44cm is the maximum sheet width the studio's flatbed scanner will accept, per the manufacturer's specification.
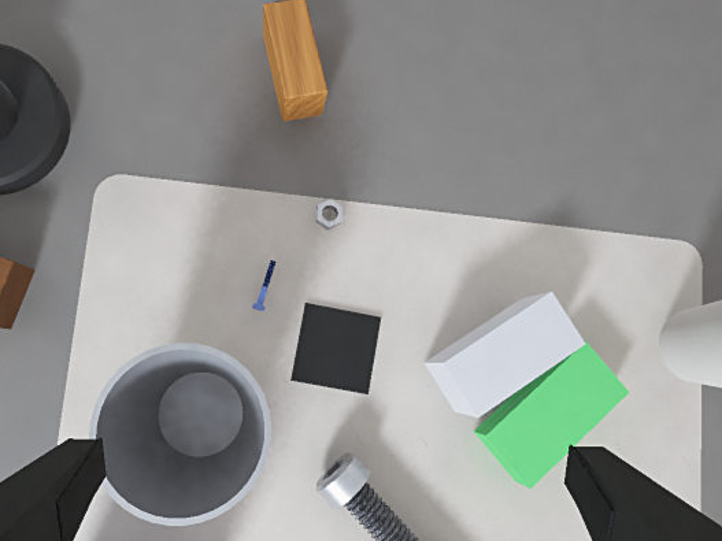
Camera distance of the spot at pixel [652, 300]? 43.3cm
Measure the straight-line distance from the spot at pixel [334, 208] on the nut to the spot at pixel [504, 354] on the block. 13.6cm
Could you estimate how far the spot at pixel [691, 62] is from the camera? 46.5cm
